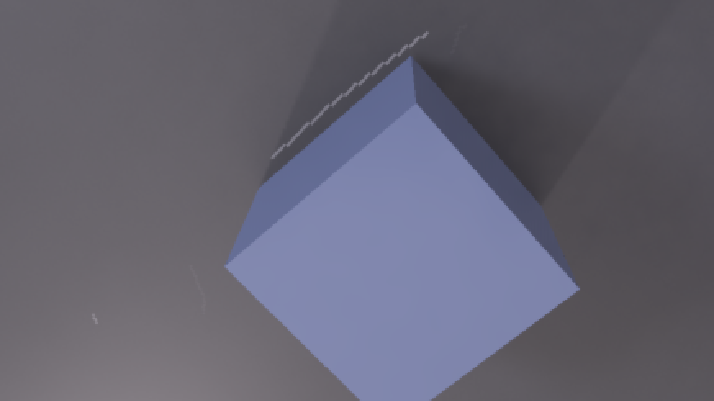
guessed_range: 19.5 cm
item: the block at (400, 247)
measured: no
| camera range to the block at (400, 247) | 16.3 cm |
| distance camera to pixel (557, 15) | 19.4 cm |
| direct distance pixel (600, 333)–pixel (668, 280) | 2.1 cm |
